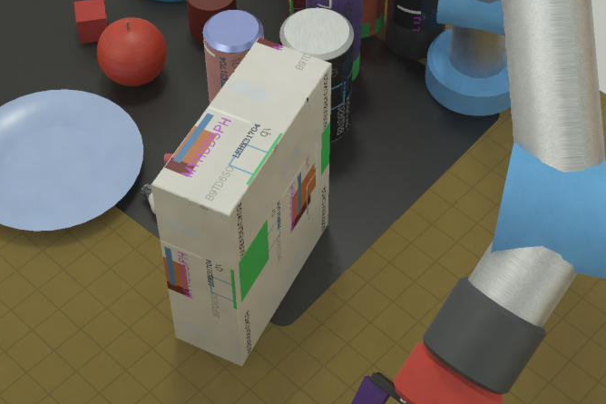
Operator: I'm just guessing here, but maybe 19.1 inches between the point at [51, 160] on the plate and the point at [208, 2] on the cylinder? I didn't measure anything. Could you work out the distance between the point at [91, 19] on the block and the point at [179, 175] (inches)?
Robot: About 16 inches.
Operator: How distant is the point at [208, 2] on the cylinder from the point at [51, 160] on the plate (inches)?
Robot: About 8.8 inches.
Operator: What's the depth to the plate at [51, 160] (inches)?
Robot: About 45 inches.
